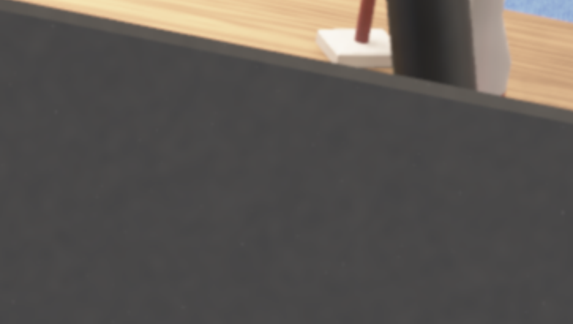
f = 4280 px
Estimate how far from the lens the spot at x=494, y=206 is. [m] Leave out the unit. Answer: 2.55
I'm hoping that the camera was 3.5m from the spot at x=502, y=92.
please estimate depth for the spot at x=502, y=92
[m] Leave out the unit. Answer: 3.46
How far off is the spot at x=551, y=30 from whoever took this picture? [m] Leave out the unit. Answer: 3.9
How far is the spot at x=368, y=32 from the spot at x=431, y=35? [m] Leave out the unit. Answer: 0.73
